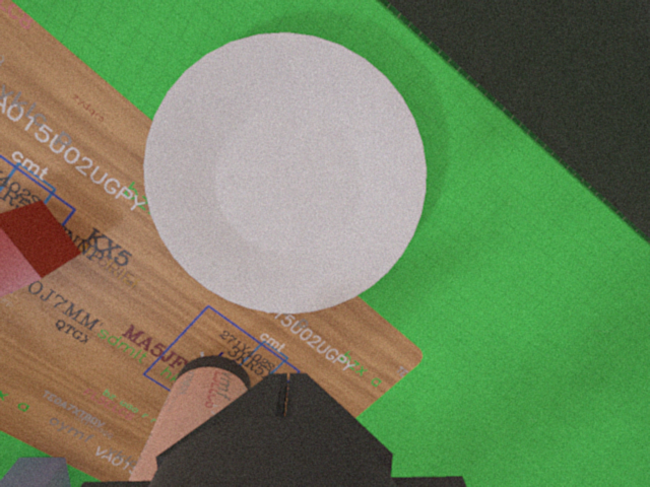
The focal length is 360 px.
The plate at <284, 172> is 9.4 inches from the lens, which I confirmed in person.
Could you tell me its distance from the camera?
9.4 inches
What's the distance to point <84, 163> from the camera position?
9.1 inches
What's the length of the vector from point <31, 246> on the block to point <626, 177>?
43.2 inches
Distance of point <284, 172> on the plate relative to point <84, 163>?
5.1 inches
